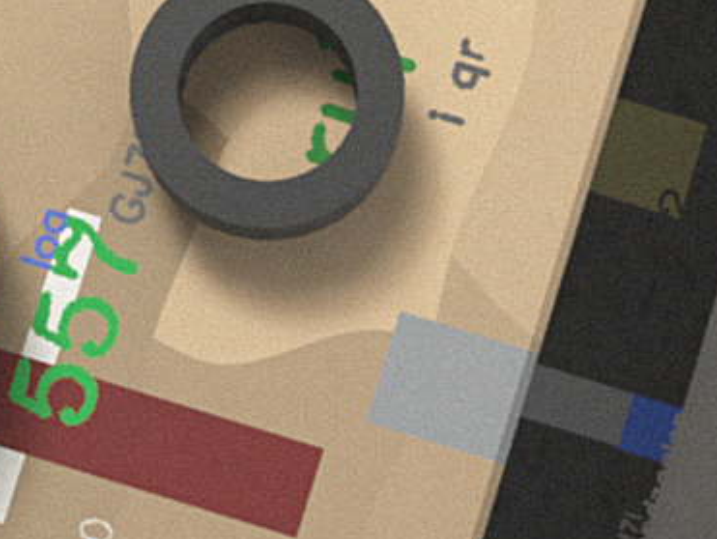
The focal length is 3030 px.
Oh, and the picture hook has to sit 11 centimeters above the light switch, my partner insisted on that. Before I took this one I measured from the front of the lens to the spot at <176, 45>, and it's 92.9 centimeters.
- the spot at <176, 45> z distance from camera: 92.9 centimeters
